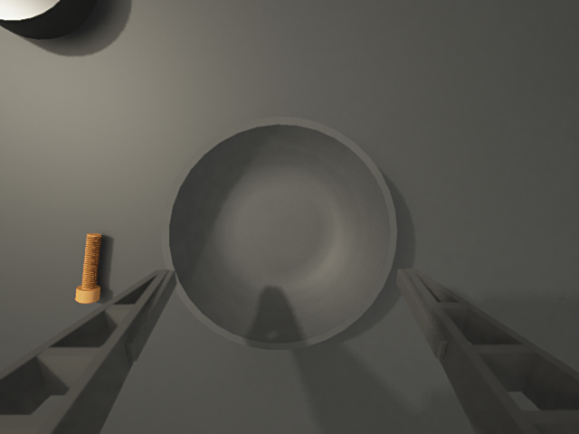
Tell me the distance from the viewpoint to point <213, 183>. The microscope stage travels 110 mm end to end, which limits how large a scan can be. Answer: Around 150 mm.
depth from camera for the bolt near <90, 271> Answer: Looks like 154 mm.
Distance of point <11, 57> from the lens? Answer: I'd say 148 mm.
